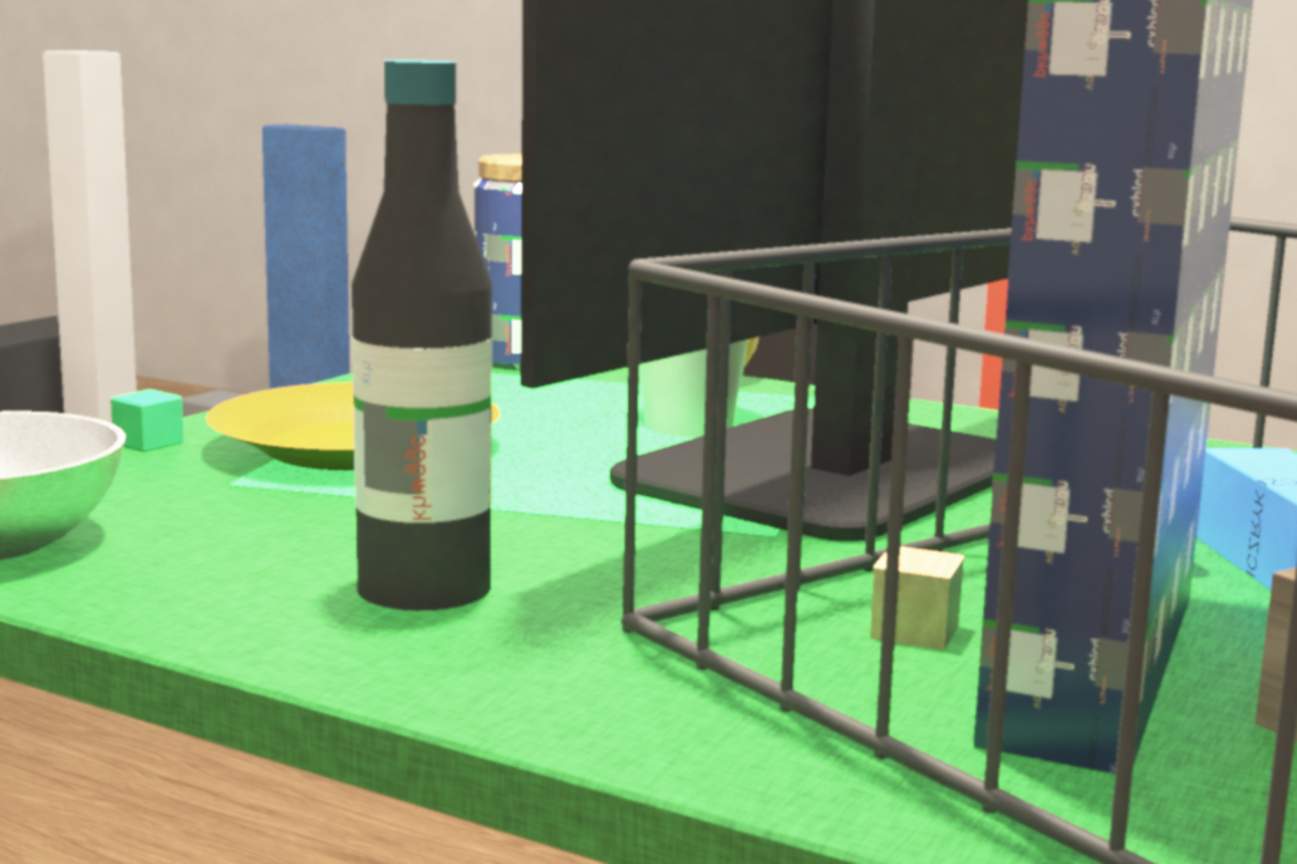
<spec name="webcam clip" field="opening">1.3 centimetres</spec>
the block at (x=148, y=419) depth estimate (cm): 94.6
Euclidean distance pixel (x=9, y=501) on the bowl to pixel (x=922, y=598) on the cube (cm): 39.9
